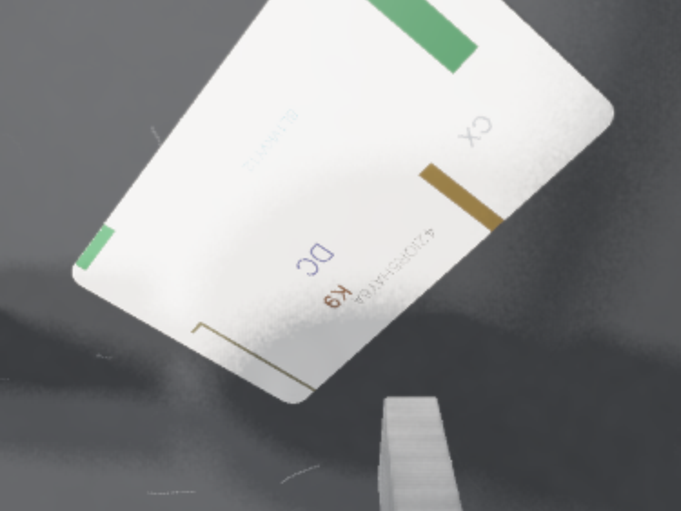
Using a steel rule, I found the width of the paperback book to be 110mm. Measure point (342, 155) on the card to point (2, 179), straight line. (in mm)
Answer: They're about 59mm apart.
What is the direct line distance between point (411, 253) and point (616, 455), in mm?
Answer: Around 74mm.
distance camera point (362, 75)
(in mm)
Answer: I'd estimate 125mm.
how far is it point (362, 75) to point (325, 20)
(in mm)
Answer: About 10mm apart.
